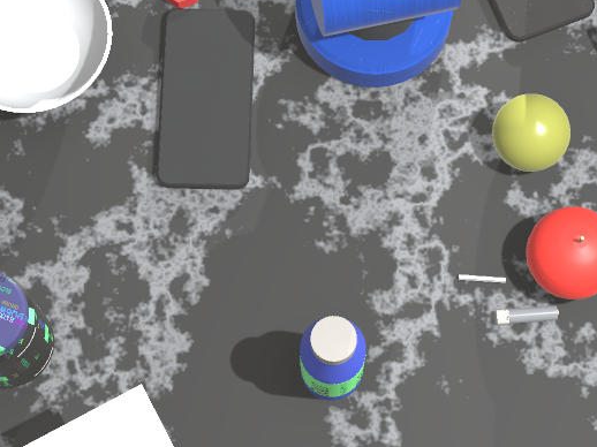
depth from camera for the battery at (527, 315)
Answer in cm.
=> 111.8
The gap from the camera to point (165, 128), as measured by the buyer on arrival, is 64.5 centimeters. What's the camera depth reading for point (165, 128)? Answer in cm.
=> 64.5
